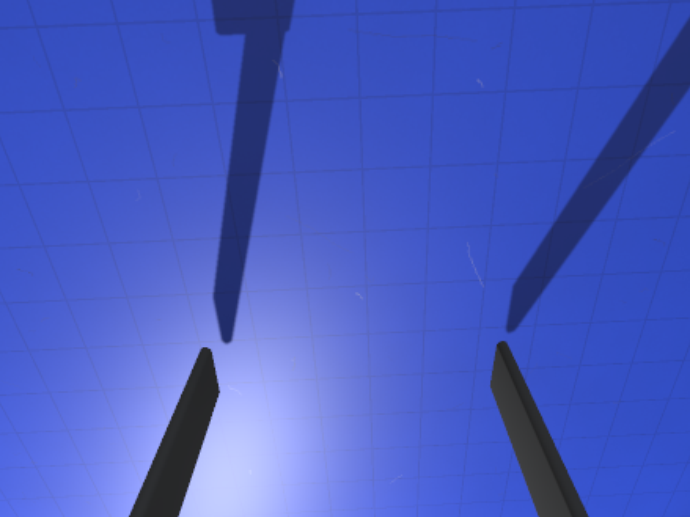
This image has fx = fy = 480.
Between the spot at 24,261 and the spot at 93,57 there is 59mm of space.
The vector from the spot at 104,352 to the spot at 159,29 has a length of 93mm.
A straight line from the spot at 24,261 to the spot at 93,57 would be 59mm long.
